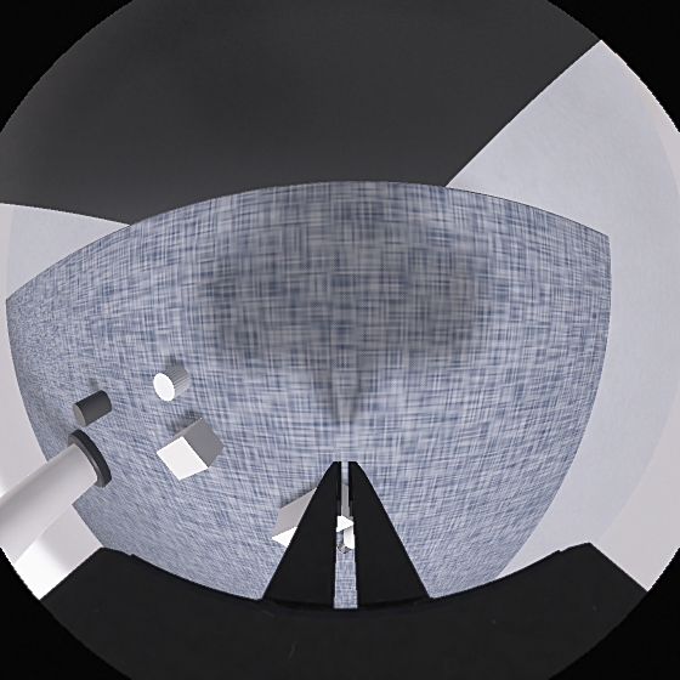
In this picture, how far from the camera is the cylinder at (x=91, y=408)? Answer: 147 mm.
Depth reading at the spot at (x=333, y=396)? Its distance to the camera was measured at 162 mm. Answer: 162 mm.
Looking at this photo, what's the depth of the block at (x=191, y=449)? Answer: 143 mm.
